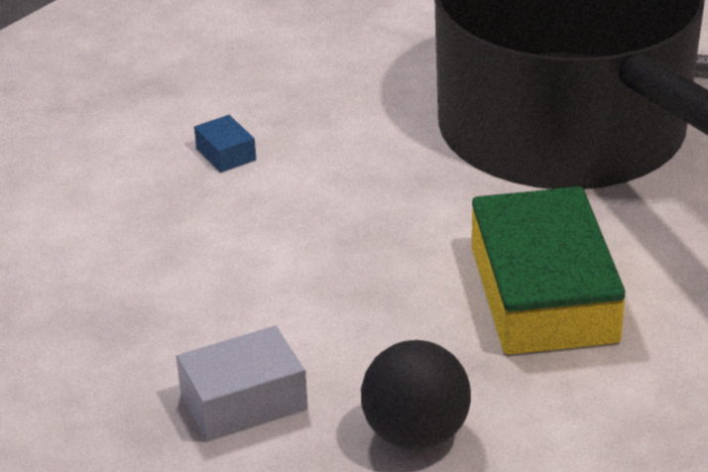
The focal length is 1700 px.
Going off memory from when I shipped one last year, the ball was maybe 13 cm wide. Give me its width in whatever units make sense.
5.5 cm

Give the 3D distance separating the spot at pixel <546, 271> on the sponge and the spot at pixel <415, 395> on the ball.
13.4 cm

